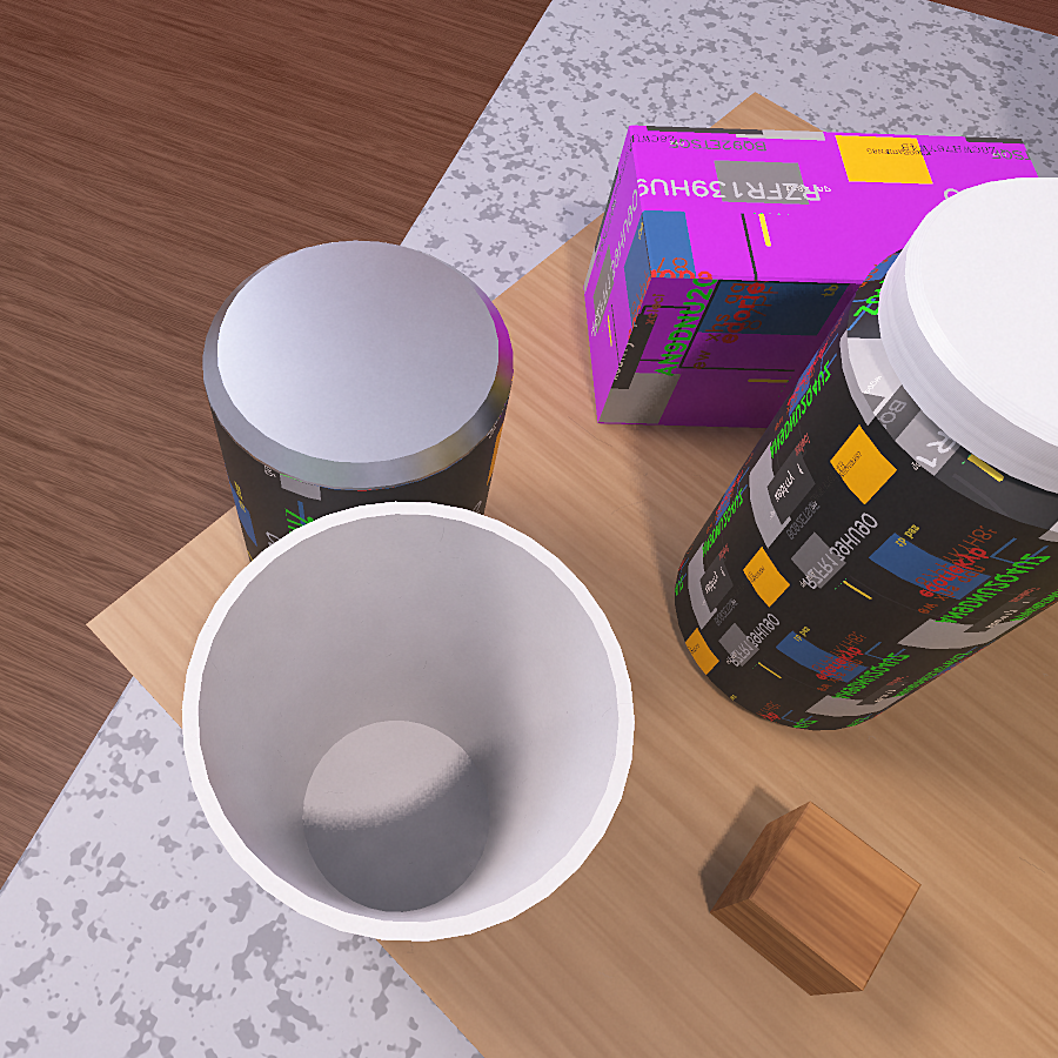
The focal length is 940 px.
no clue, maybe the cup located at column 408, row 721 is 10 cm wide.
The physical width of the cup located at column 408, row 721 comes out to 9 cm.
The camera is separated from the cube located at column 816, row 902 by 24 cm.
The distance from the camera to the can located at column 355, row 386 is 21 cm.
